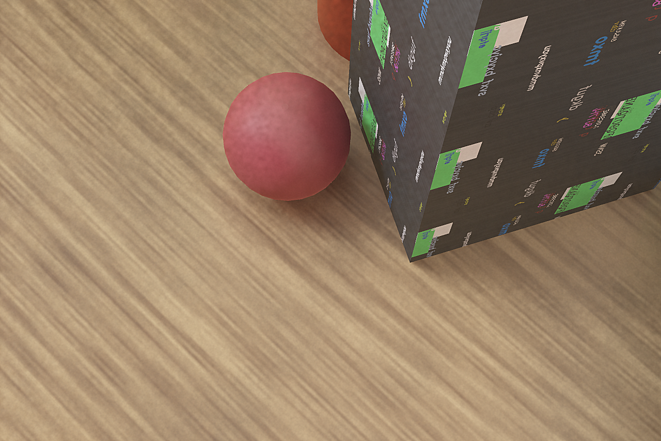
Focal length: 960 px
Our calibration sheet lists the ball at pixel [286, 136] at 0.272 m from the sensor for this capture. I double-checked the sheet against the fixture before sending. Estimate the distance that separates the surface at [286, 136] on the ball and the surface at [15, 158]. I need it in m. 0.096 m.
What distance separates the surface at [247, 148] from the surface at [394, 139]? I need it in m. 0.043 m.
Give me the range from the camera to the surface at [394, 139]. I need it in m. 0.268 m.
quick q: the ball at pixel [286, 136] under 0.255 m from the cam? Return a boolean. False
